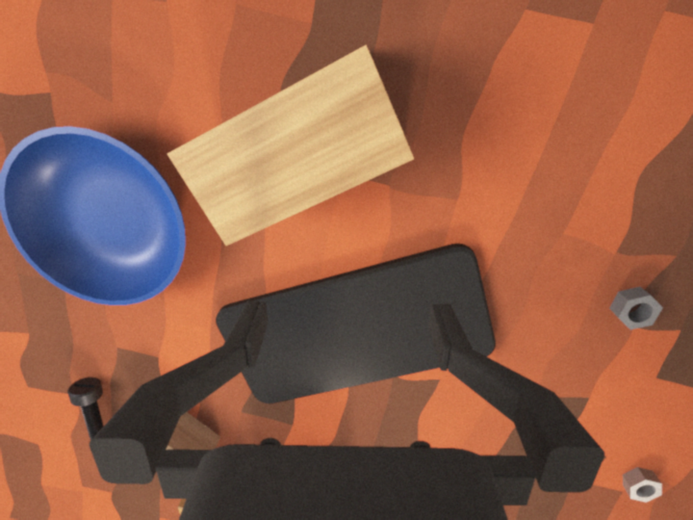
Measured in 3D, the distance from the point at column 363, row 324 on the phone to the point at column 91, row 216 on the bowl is 6.4 inches.
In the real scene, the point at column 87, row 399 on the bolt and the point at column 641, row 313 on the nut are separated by 13.3 inches, point to point.
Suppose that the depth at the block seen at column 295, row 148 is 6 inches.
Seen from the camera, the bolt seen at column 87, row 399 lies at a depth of 10.4 inches.
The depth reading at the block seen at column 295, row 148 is 6 inches.
